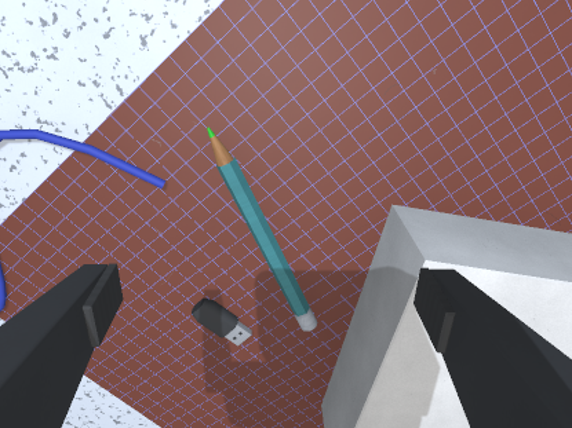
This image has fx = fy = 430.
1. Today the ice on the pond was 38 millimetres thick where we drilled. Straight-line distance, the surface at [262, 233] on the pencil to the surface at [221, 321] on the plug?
62 millimetres
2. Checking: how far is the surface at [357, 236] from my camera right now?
231 millimetres
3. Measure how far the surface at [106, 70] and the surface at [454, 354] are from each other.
175 millimetres
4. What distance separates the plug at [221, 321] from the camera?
242 millimetres
